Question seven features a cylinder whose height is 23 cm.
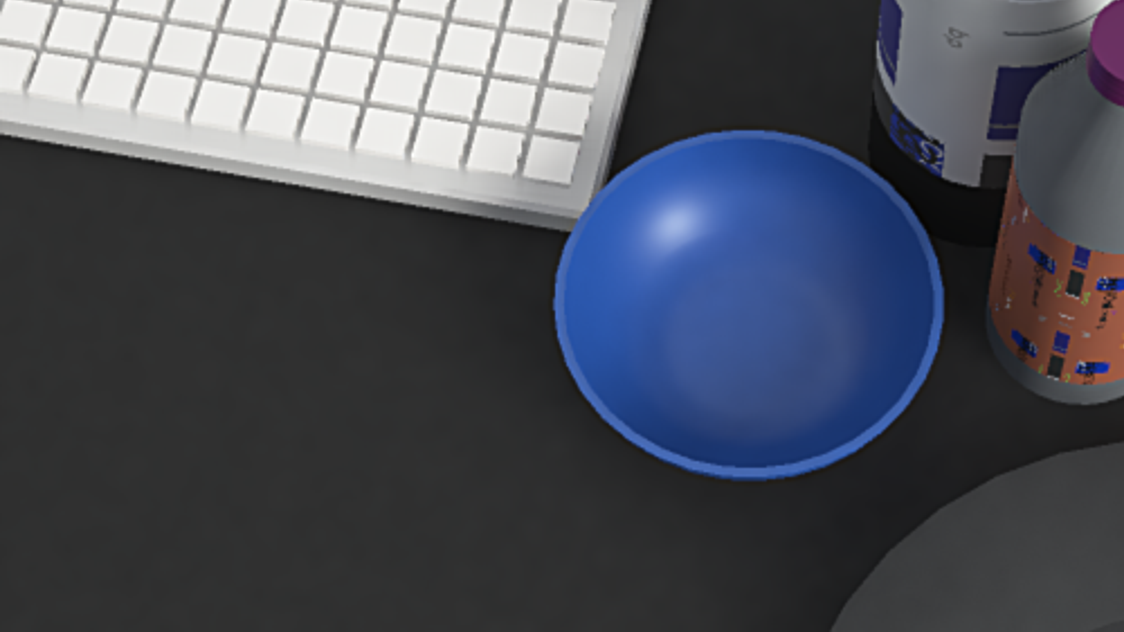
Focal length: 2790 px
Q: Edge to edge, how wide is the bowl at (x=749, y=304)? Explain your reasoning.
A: Depth ≈ 87.9 cm
Opposite edges: (556, 305), (940, 305)
Apparent size = 940 − 556 = 384 px
Physical size = depth × apparent size ÷ focal length = 87.9 × 384 ÷ 2790 = 12.1 cm
